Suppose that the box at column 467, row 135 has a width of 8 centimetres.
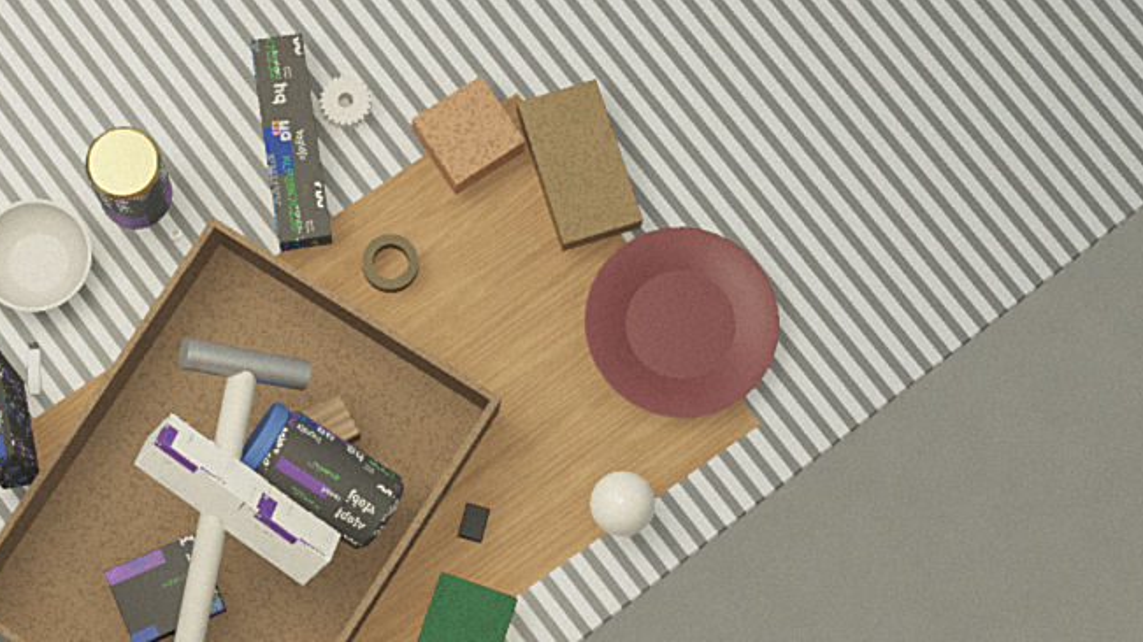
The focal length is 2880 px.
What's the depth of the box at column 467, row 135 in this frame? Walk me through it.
True size ~ 8.0 cm (from the question)
Edge pixels: (431, 159), (504, 110)
Size in pixels = sqrt((504 - 431)**2 + (159 - 110)**2) = 88 px
Distance = focal length * true size / size in pixels = 2880 * 8.0 / 88 = 261.8 cm
